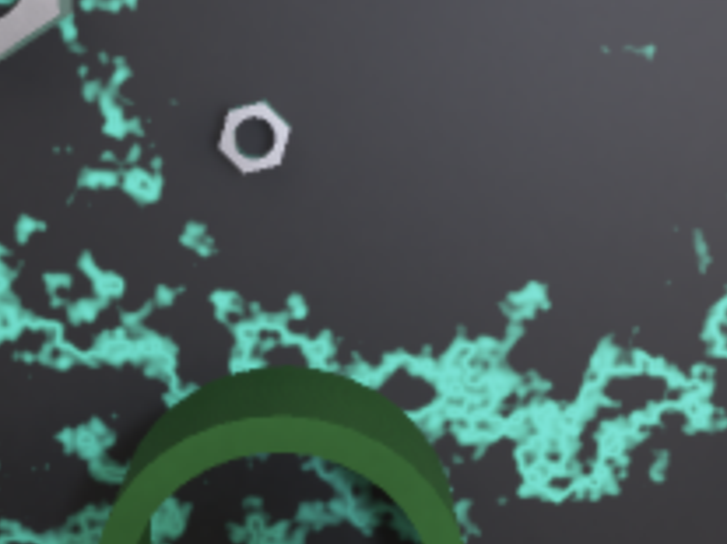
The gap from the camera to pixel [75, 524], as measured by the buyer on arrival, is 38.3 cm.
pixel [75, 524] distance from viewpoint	38.3 cm
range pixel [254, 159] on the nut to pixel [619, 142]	8.9 cm
